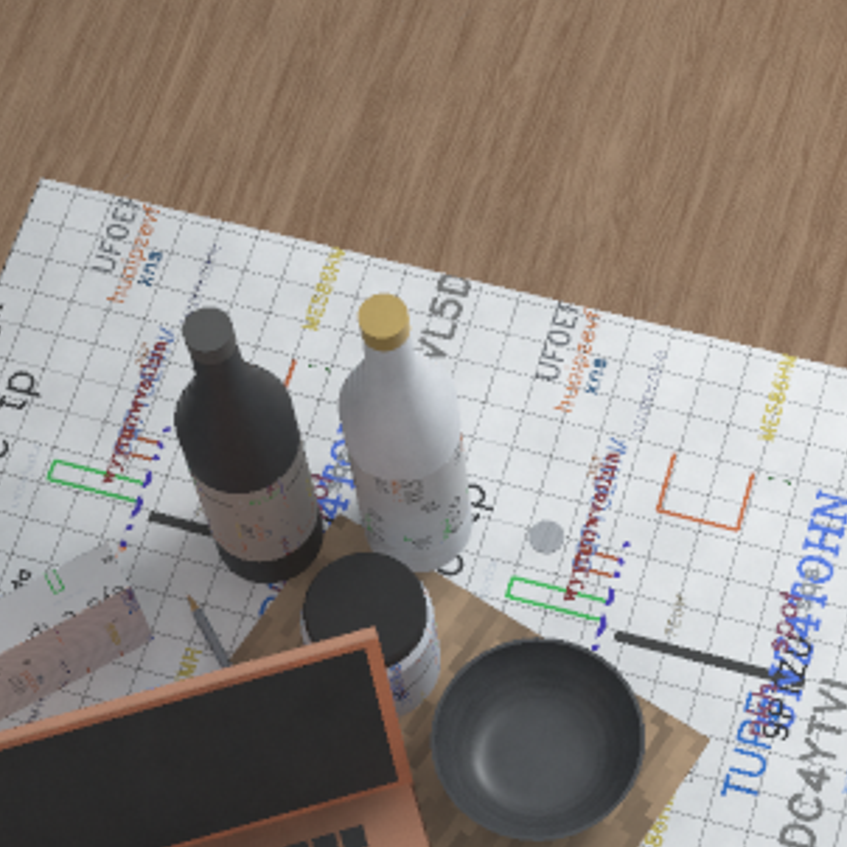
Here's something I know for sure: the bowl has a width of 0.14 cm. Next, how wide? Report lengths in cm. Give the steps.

0.14 cm can't be right, so I'll go by the picture.
Depth ≈ 169.6 cm
Opposite edges: (433, 739), (643, 739)
Apparent size = 643 - 433 = 210 px
Focal length ≈ 2560 px
True size = depth * apparent size / focal length = 169.6 * 210 / 2560 = 13.9 cm
